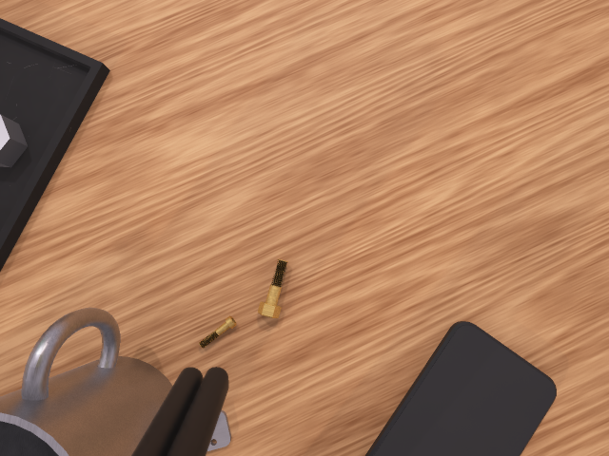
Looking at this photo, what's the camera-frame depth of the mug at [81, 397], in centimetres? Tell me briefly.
About 18.5 cm from the camera.
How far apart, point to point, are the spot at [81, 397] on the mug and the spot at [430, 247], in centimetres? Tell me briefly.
approx 21.8 cm
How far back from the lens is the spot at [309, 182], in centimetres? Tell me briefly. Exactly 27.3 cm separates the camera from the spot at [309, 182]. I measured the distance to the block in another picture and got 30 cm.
27.3 cm from the camera.
